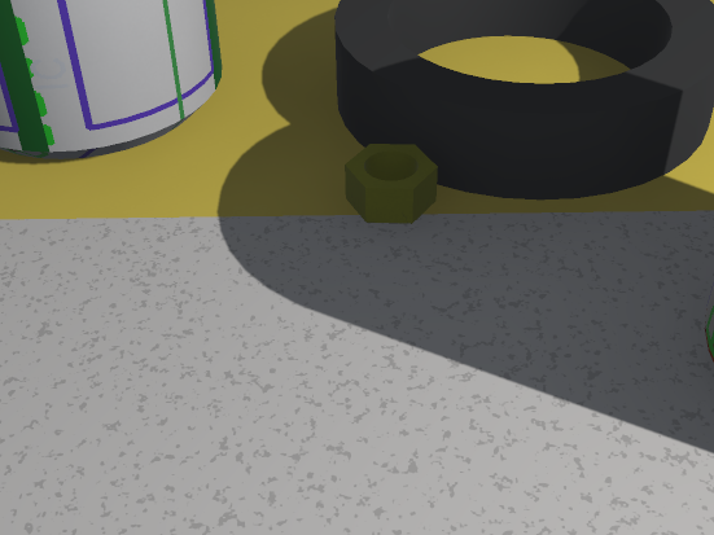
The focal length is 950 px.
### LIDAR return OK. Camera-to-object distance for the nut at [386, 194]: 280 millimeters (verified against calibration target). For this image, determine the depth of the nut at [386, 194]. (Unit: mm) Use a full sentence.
The distance from the camera to the nut at [386, 194] is 280 millimeters.

